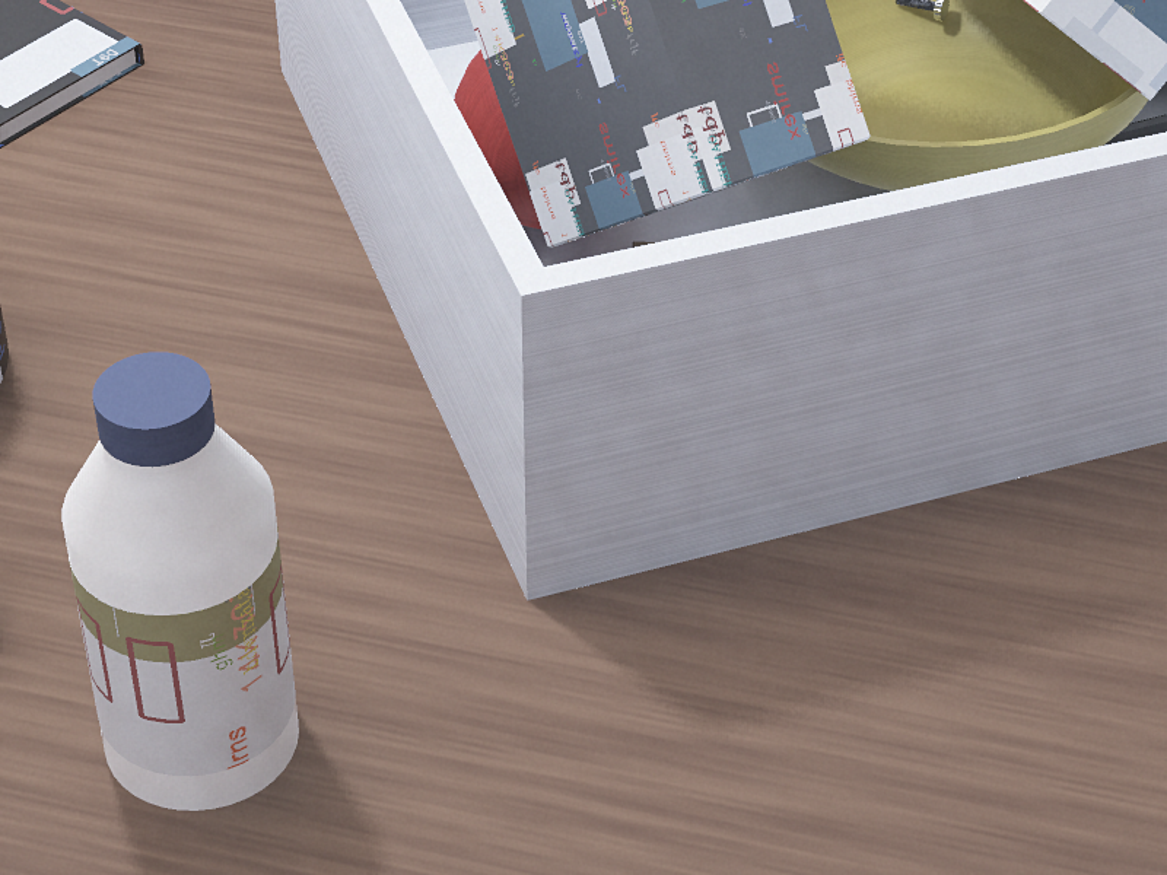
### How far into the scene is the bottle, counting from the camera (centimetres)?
68.5 cm

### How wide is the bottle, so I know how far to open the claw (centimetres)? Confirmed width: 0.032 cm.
About 5.5 cm, going by the photo. Is 0.032 cm a typo?

